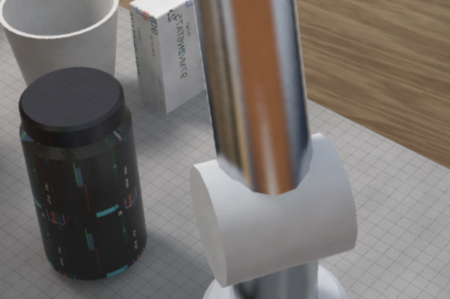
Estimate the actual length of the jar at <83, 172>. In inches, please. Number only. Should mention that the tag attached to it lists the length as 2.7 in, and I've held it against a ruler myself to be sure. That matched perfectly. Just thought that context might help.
2.7

